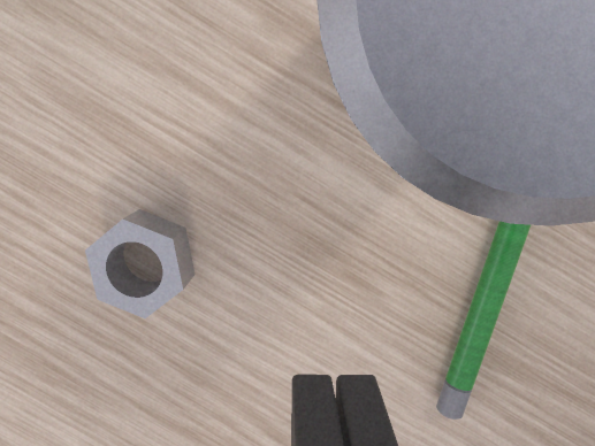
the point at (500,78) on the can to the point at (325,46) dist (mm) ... 19
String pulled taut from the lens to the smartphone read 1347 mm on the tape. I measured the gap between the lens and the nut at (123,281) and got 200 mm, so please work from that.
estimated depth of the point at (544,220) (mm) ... 64
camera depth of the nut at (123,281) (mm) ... 200
